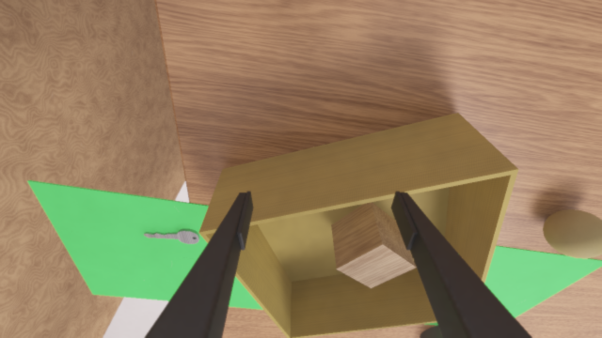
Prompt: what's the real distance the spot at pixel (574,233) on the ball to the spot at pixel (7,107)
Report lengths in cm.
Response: Straight line: 73.9 centimetres.

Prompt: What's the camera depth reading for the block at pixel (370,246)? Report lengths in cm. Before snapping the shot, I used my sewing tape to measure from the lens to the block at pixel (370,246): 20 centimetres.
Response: No need to estimate: it's 20 centimetres.

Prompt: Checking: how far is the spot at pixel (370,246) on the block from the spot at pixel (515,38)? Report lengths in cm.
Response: 16.2 centimetres

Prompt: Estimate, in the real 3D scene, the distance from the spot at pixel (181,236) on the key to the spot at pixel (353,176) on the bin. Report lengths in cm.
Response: Straight line: 19.1 centimetres.

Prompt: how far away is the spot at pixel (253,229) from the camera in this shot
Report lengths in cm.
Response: Depth: 23.6 centimetres.

